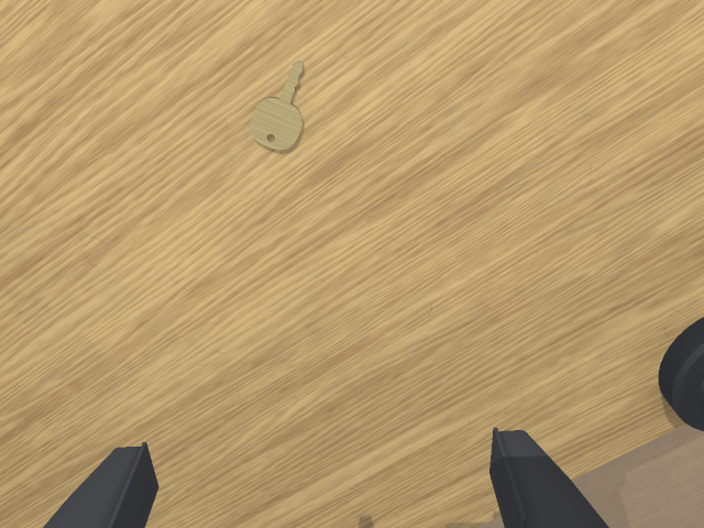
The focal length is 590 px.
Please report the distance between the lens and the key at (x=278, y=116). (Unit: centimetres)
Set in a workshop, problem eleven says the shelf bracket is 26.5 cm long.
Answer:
29.4 cm.
